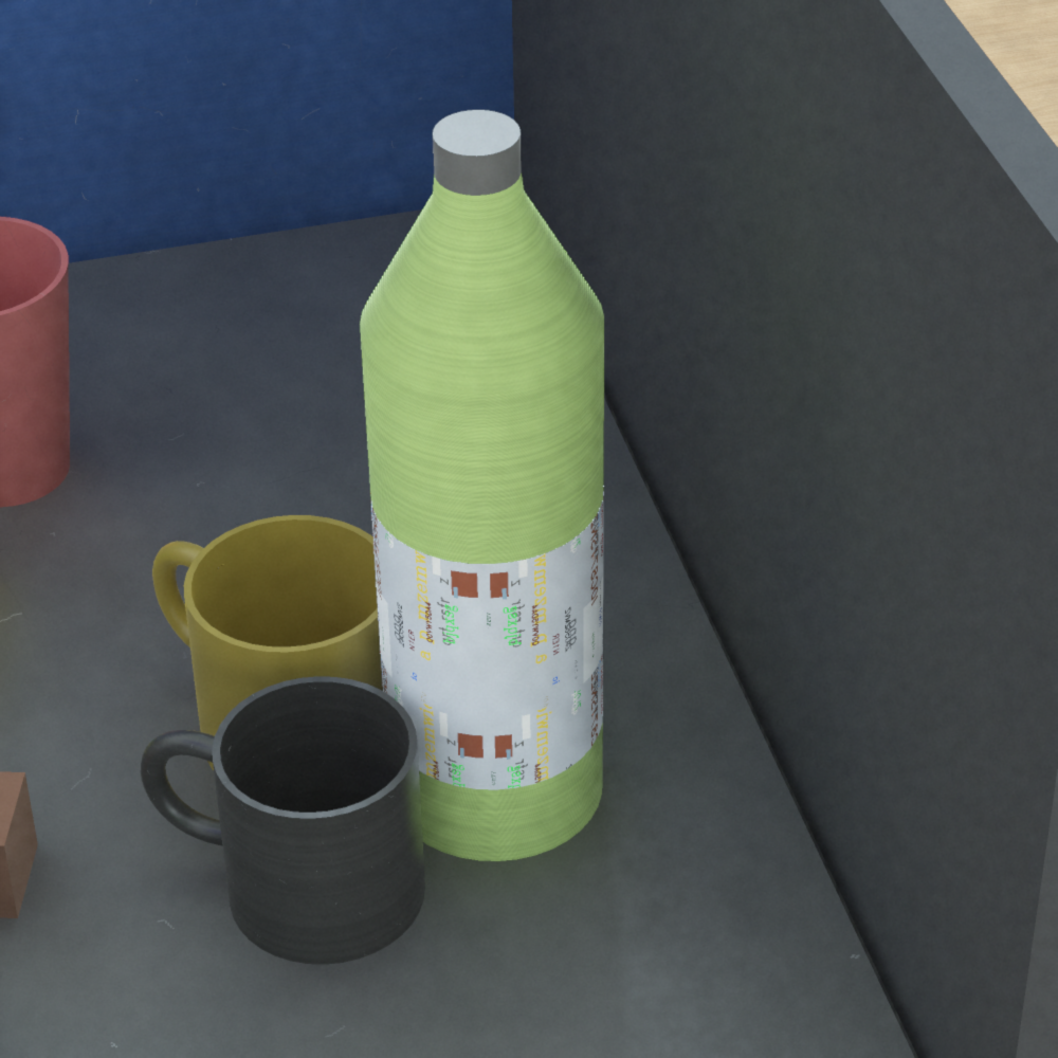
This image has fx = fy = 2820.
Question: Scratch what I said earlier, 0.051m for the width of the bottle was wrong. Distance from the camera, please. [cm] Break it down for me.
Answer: True size: about 8.6 cm
Endpoints: (370, 485), (603, 485)
Apparent size = 603 - 370 = 233 px
Distance = focal length * true size / apparent size = 2820 * 8.6 / 233 = 104.1 cm
